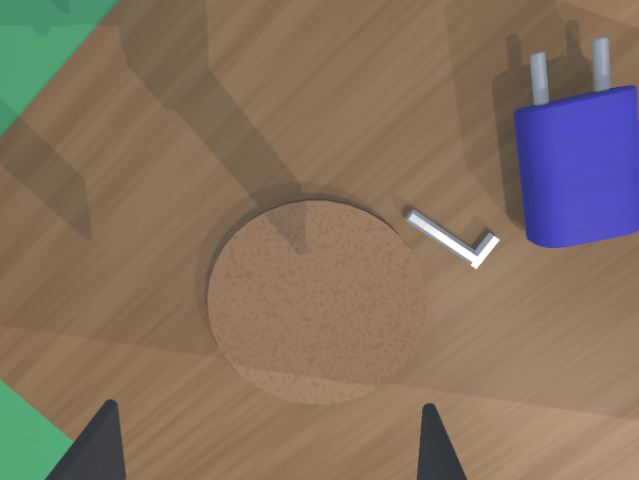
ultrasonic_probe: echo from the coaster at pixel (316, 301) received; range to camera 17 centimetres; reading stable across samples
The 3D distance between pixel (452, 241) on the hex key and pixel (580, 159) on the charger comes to 4.7 centimetres.
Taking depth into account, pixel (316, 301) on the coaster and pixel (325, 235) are 2.6 centimetres apart.
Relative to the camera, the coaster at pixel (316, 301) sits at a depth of 17 centimetres.
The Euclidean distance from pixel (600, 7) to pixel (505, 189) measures 6.4 centimetres.
